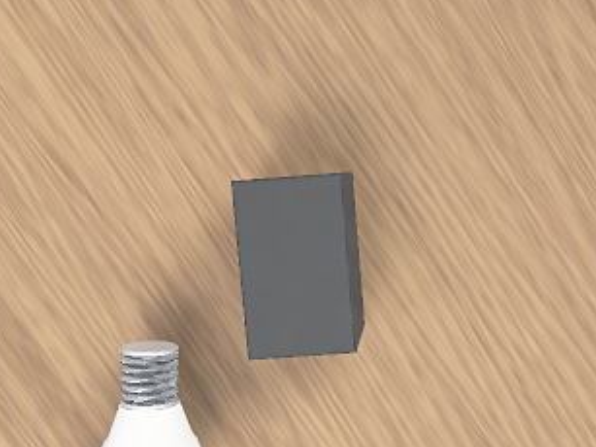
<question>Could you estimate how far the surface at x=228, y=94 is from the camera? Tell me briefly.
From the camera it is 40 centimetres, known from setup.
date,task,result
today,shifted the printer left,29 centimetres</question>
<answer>Based on your figure, 40 centimetres.</answer>
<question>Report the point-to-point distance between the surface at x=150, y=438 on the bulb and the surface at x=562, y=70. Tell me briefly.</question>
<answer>Straight line: 24.7 centimetres.</answer>
